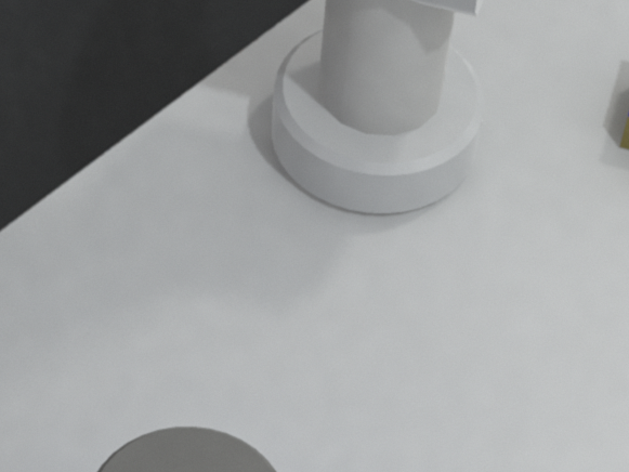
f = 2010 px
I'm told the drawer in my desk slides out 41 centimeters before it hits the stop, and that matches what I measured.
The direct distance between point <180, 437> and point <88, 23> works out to 41 centimeters.
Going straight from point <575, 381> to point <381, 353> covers 9 centimeters.
